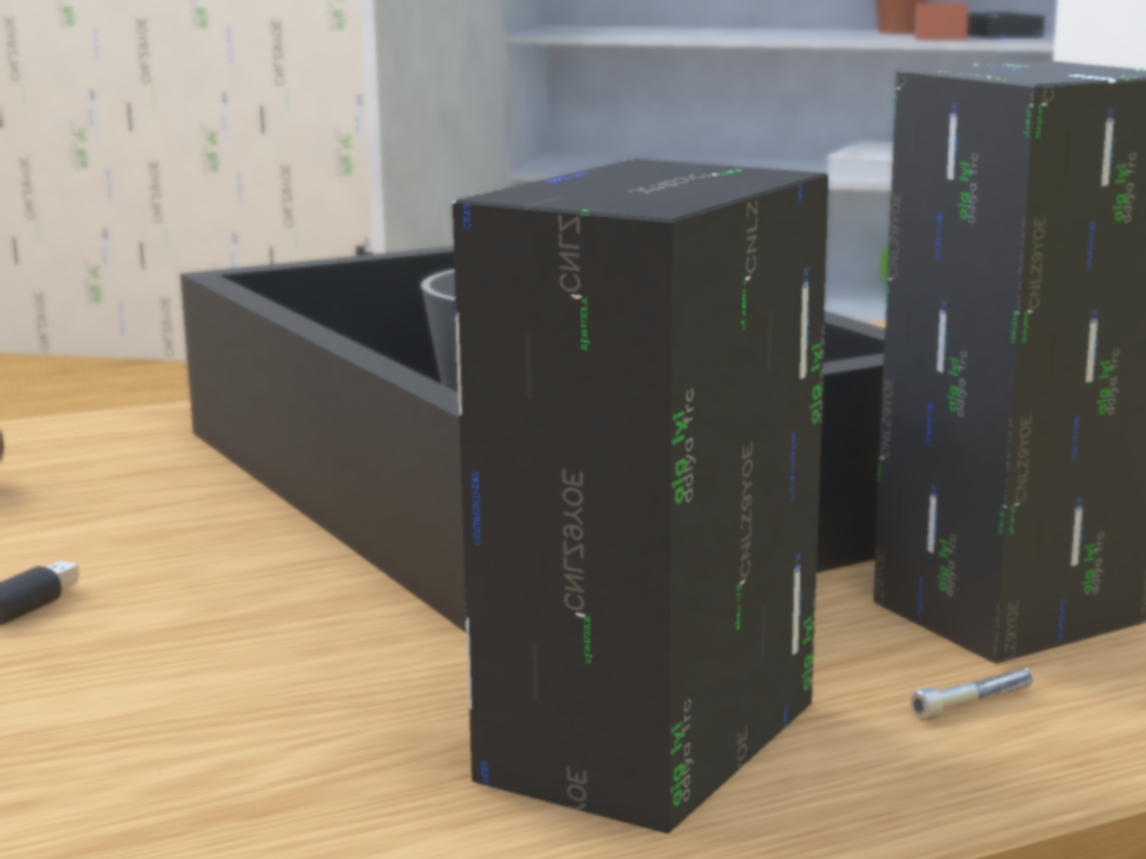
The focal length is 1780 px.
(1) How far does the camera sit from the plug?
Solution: 60.8 cm
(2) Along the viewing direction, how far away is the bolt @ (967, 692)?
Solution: 53.7 cm
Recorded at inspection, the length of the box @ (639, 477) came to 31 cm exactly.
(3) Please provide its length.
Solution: 31 cm
